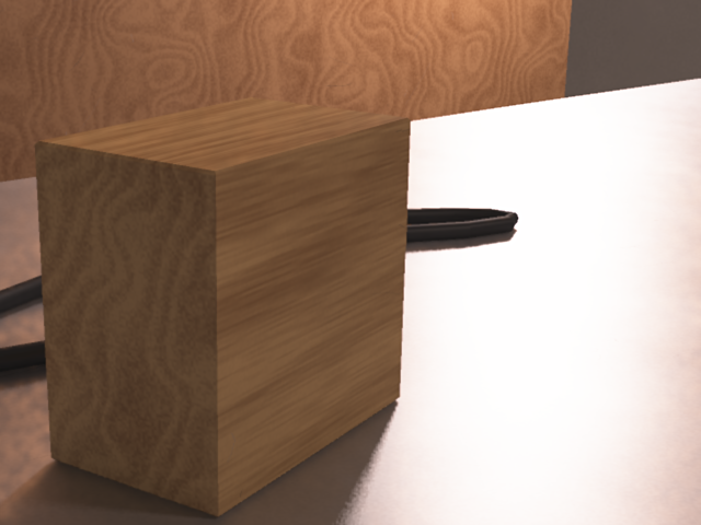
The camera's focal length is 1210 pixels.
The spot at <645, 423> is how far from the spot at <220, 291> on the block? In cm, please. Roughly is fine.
10 centimetres
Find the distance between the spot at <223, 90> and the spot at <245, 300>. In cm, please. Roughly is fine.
65 centimetres
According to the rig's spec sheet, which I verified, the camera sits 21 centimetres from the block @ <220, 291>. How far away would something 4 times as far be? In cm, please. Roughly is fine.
84 centimetres
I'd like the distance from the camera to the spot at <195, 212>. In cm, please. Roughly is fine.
21 centimetres
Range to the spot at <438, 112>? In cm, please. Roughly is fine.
107 centimetres
